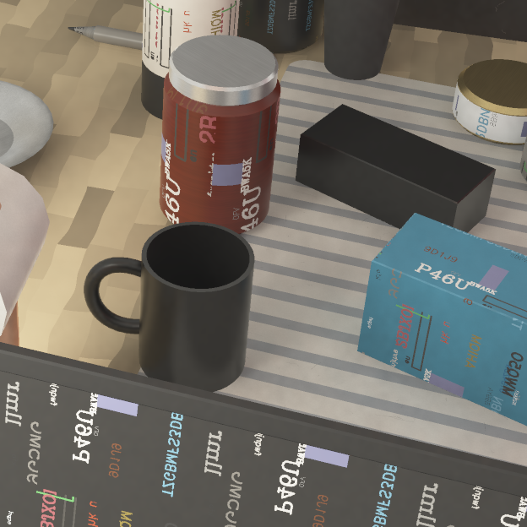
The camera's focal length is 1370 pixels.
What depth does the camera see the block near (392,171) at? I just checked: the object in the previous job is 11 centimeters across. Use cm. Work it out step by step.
Real span: about 7.1 cm
Edges: (375, 217), (411, 133)
Span in the image = sqrt((411 - 375)^2 + (217 - 133)^2) = 91 px
Distance from the camera = focal length * real span / span in the image = 1370 * 7.1 / 91 = 106.9 cm
